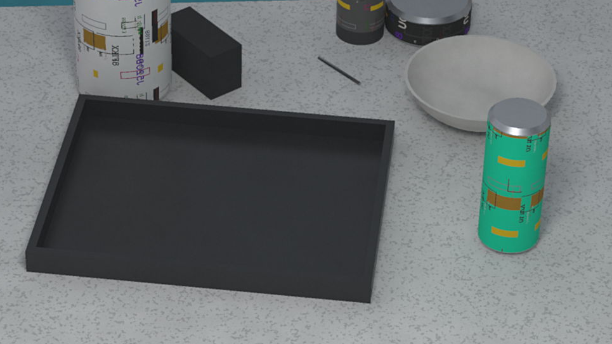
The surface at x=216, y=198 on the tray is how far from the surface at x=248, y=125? 0.4 feet.
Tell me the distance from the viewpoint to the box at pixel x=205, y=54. 6.9 feet.
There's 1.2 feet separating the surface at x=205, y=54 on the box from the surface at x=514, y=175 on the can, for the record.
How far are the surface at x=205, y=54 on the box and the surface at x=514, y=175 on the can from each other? 1.2 feet.
